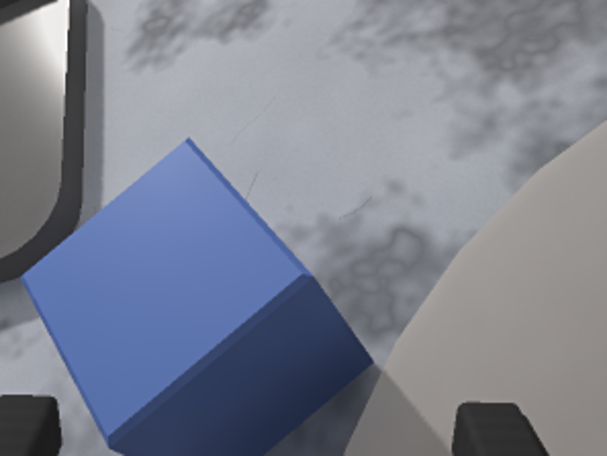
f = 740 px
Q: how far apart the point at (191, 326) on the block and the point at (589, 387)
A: Roughly 7 centimeters
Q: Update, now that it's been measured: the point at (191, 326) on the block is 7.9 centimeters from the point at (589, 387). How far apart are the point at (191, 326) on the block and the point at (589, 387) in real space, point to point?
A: 7.9 centimeters
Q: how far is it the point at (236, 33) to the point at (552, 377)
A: Roughly 15.7 centimeters
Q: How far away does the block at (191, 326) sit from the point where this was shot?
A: Roughly 14 centimeters
